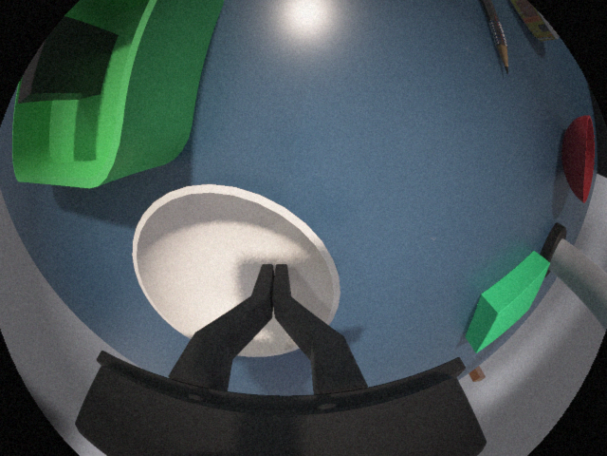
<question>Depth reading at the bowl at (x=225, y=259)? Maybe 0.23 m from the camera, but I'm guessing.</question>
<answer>approximately 0.106 m</answer>
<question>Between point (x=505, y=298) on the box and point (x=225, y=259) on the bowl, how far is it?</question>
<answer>approximately 0.26 m</answer>
